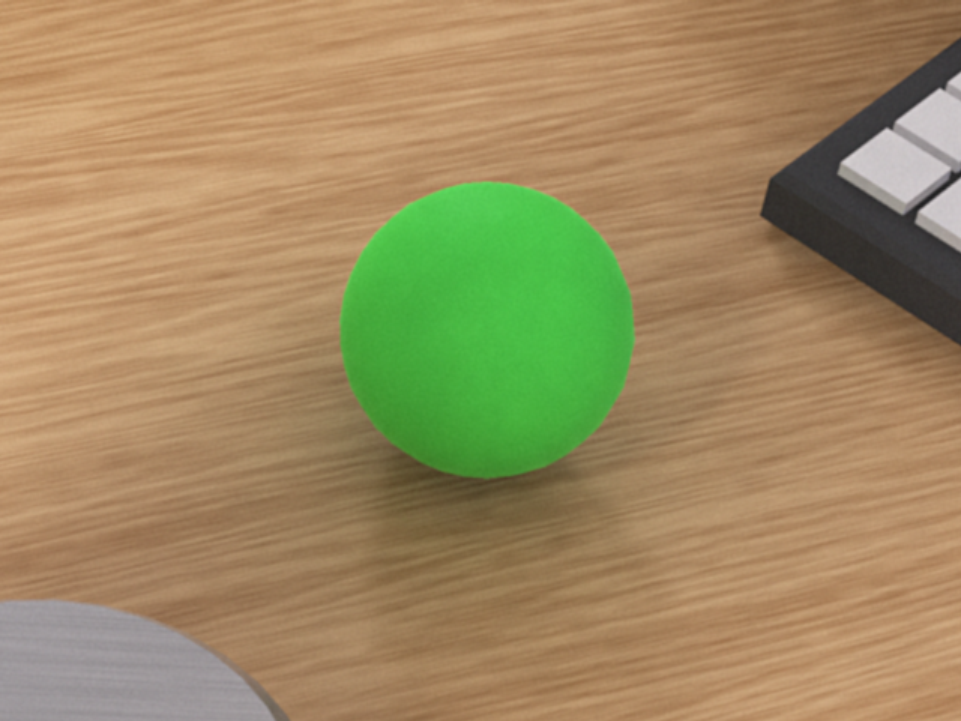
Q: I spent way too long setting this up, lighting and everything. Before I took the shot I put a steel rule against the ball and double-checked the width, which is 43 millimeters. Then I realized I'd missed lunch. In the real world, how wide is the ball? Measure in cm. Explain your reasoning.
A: True span = 4.3 cm, as given
Answer: 4.3 cm
